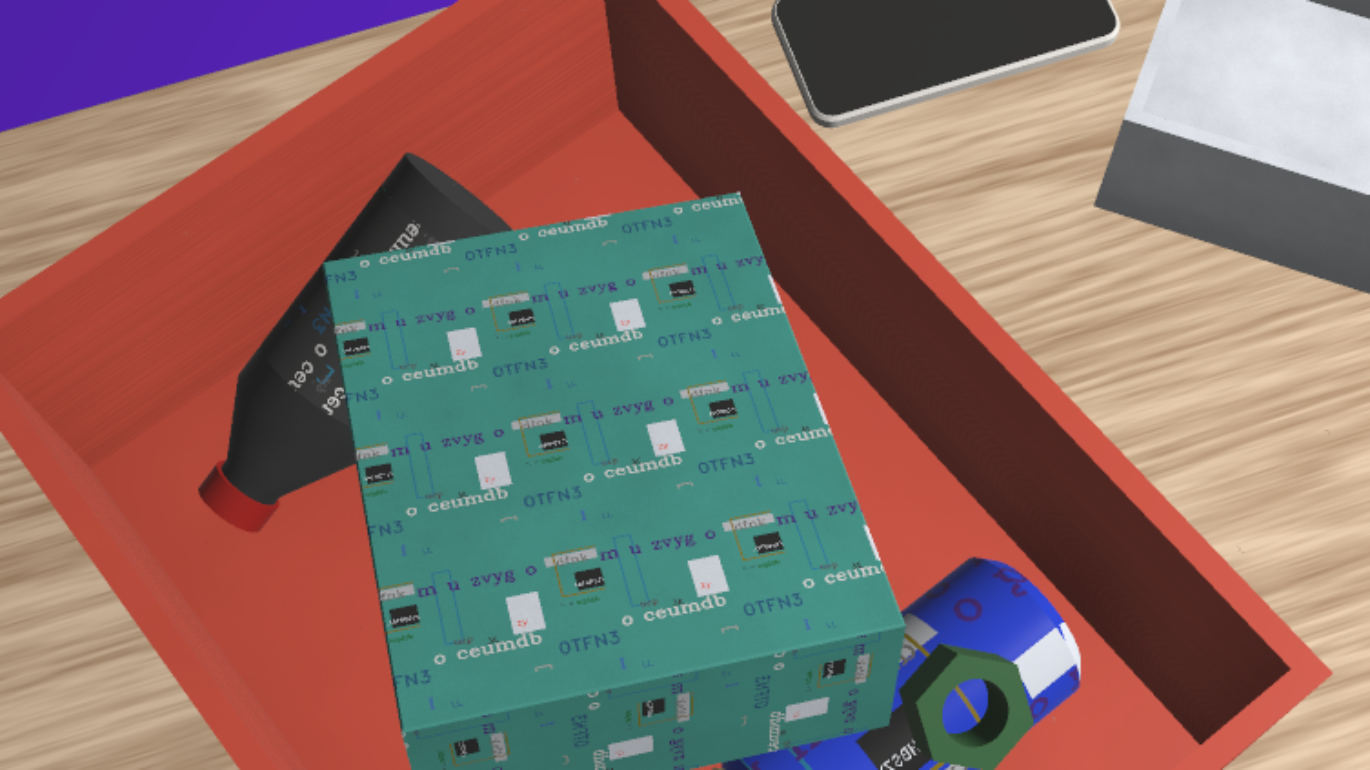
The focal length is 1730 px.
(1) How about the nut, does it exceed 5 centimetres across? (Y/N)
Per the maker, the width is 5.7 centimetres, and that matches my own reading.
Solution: Y.
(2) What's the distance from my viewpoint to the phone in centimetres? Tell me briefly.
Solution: The depth is 105.8 centimetres.
